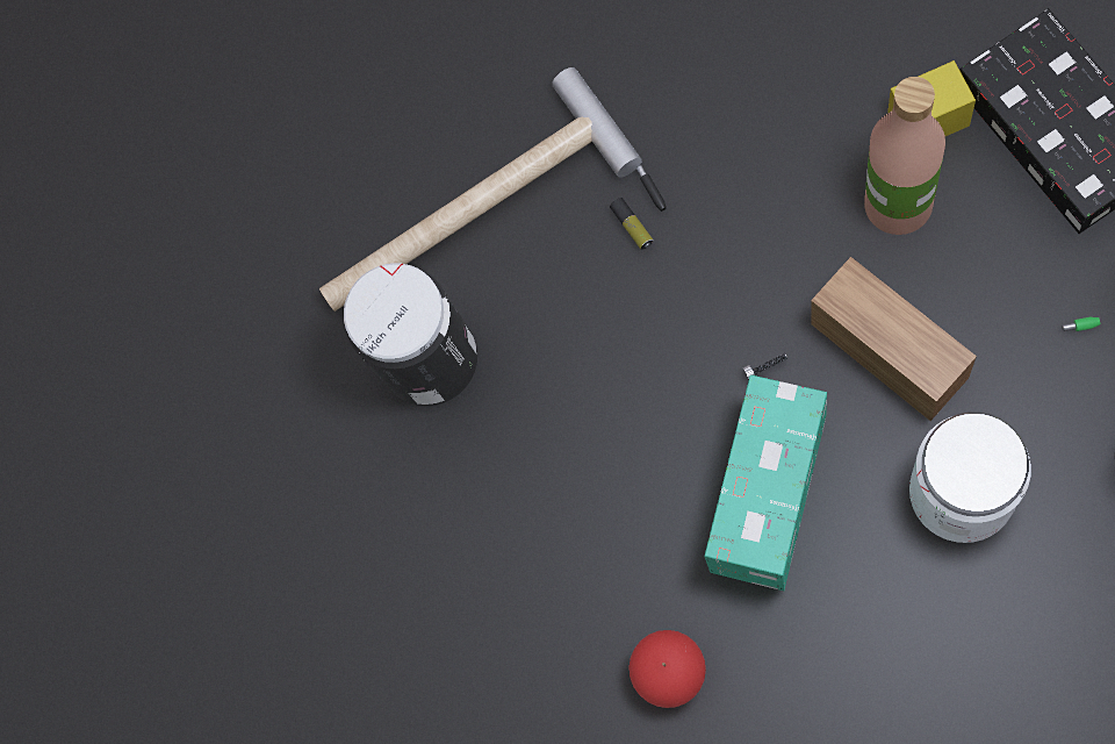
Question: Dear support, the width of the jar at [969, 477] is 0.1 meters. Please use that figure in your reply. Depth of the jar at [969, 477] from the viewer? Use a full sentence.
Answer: The jar at [969, 477] sits 1.59 meters from the camera.

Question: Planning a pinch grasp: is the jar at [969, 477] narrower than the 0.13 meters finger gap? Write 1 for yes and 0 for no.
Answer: 1

